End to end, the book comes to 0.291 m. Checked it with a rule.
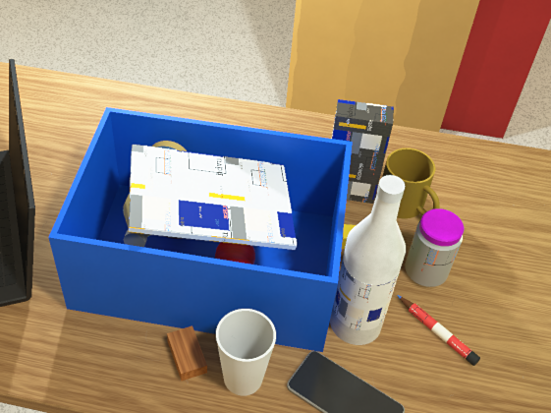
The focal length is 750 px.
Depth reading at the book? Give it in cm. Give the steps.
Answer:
Real size ≈ 29.1 cm (from the question)
Opposite edges: (129, 188), (290, 205)
Size in the image = √((290 - 129)² + (205 - 188)²) = 162 px
Distance from the camera = focal length · real size / size in the image = 750 · 29.1 / 162 = 134.7 cm
